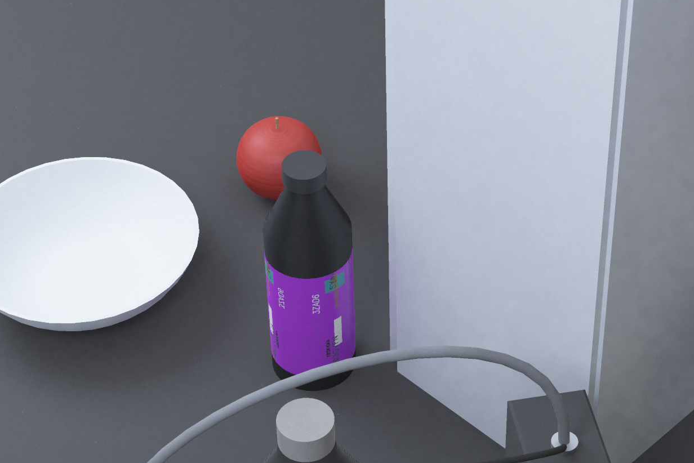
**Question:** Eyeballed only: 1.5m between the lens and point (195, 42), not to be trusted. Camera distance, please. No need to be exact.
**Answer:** roughly 1.8m

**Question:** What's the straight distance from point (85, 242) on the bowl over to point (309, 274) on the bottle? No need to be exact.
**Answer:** roughly 0.3m

